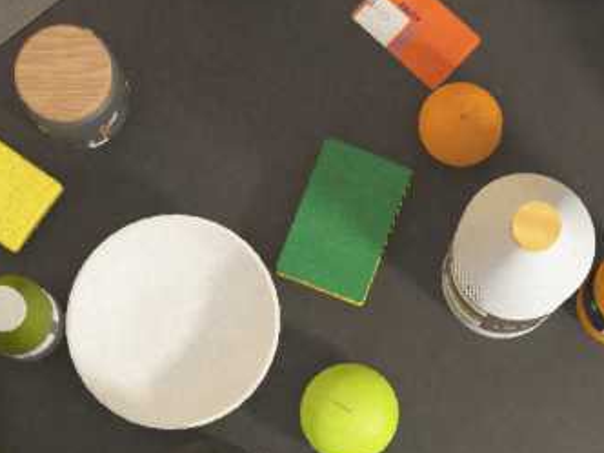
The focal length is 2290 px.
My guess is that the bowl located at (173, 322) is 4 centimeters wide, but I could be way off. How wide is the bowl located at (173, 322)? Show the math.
Distance from the camera ≈ 164.9 cm
Opposite edges: (97, 397), (249, 245)
Size in the image = √((249 - 97)² + (397 - 245)²) = 215 px
Physical size = distance from the camera × size in the image / focal length = 164.9 × 215 / 2290 = 15.5 cm
